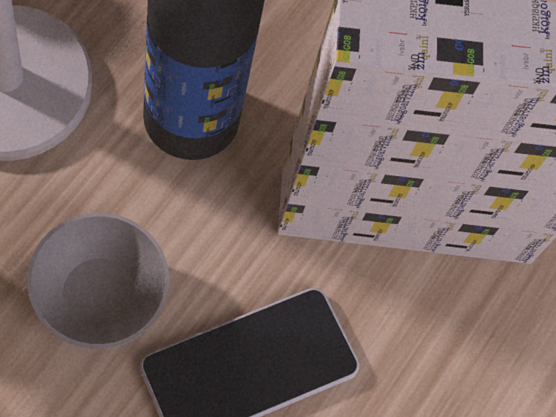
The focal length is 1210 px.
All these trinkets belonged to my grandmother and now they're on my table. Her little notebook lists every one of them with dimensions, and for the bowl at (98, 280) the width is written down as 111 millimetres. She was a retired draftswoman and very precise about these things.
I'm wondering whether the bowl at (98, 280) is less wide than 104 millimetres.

no

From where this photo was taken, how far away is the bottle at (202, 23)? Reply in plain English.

The depth is 850 millimetres.

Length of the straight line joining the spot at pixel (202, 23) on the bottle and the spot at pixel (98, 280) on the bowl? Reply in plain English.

Straight line: 259 millimetres.

